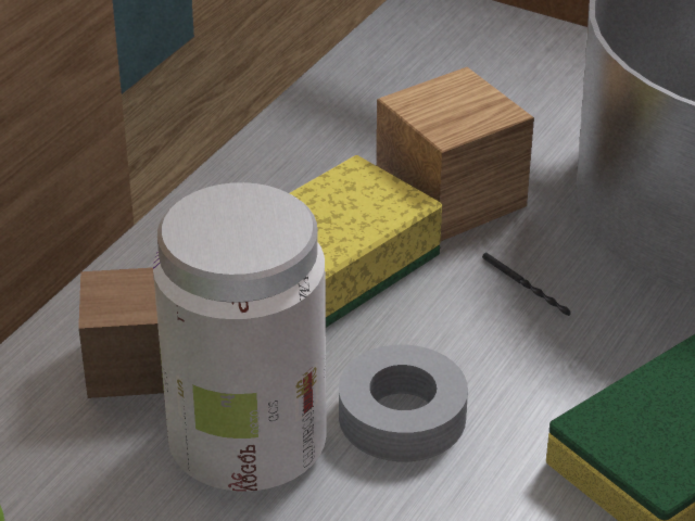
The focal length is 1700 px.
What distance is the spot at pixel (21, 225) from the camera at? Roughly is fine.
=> 132 cm
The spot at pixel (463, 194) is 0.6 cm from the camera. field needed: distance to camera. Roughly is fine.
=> It looks closer to 91 cm, so I'd double-check that 0.6 cm.
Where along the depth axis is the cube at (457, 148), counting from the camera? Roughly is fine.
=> 89 cm
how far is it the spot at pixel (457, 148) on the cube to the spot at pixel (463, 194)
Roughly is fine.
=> 3 cm
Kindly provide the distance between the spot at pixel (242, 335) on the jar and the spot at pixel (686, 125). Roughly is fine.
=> 26 cm
